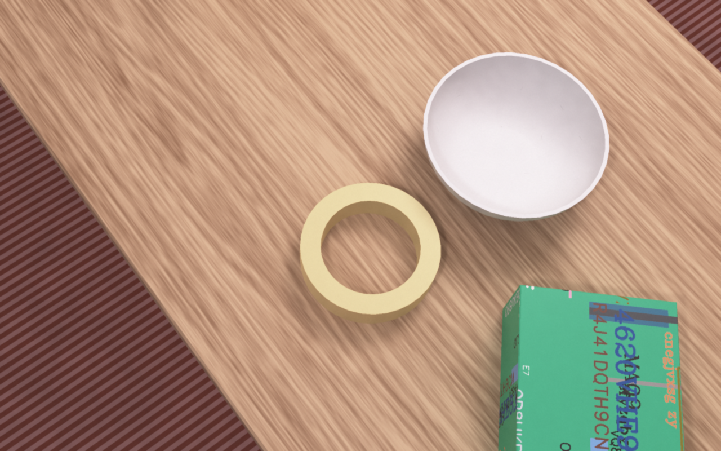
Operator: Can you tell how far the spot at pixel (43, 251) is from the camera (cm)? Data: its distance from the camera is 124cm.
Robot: That's 124cm.
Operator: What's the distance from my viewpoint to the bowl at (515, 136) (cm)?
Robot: 70cm from the camera.
